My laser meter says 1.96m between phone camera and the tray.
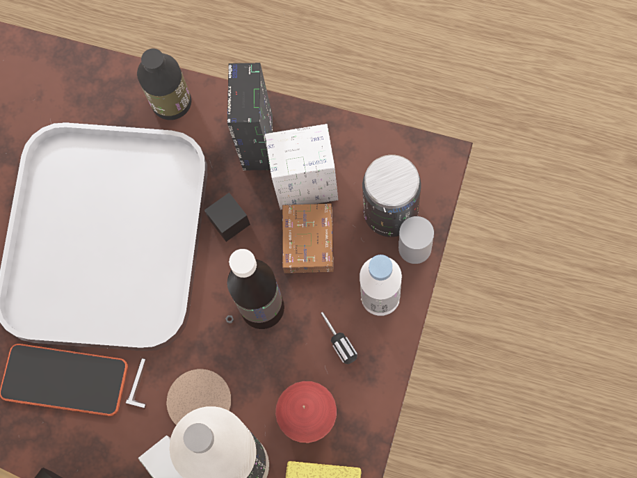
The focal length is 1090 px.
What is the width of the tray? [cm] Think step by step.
Depth = 196.0 cm, as given
Edge pixels: (8, 224), (197, 249)
Apparent size = √((197 − 8)² + (249 − 224)²) = 191 px
True size = depth × apparent size / focal length = 196.0 × 191 / 1090 = 34.3 cm
